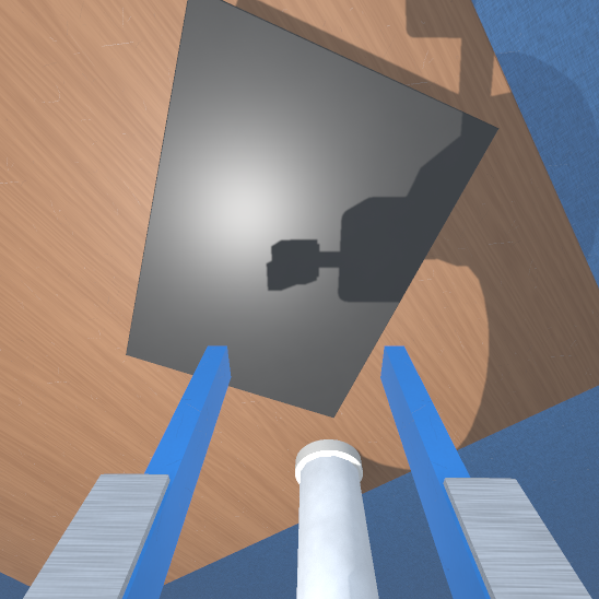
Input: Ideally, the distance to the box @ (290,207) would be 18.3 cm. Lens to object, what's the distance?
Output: about 21.5 cm
